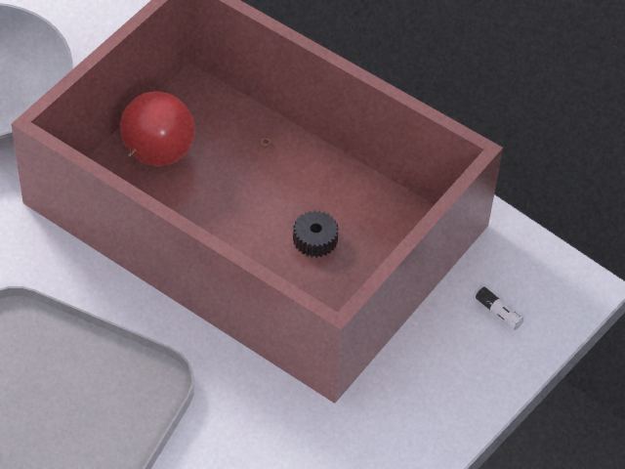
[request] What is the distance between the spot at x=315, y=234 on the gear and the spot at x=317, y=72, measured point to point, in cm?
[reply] I get 16 centimeters.
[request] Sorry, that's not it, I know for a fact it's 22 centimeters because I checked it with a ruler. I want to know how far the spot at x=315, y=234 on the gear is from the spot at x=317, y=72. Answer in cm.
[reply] 22 centimeters
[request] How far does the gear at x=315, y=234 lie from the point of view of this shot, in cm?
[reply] 237 centimeters.
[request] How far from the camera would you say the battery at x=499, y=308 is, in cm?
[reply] It's 232 centimeters away.
